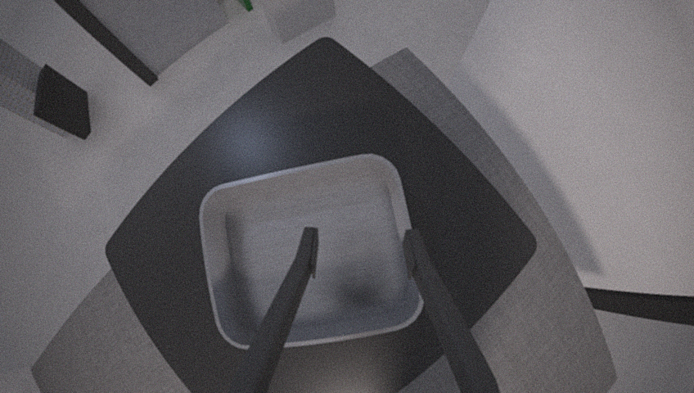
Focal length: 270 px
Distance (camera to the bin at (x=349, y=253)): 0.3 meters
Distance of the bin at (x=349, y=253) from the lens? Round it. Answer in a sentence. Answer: I'll go with the given 0.3 meters.
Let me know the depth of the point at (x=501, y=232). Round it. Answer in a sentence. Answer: That's 0.3 meters.
